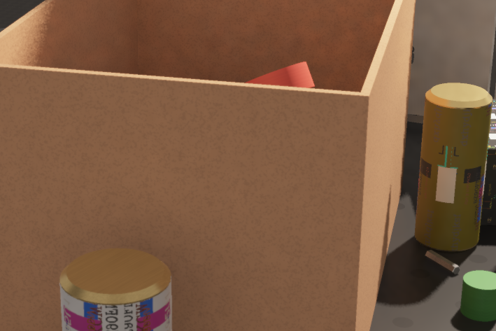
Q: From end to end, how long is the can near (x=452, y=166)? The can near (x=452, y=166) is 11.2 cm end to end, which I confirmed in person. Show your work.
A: Actual span = 11.2 cm (as stated)
No estimate is needed, so the answer is 11.2 cm.
